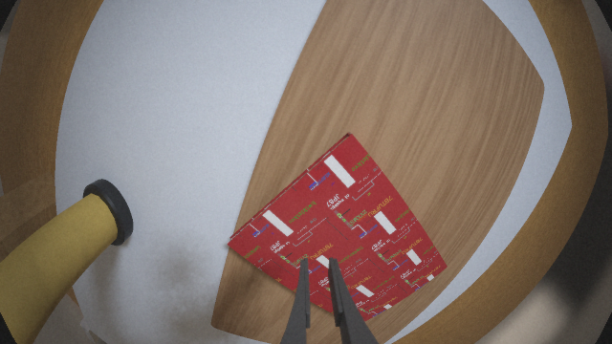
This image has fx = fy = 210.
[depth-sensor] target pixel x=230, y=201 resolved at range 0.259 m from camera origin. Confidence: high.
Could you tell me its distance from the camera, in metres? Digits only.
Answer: 0.259
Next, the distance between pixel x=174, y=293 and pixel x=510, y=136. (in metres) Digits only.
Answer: 0.711
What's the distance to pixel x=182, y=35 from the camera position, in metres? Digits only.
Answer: 0.188
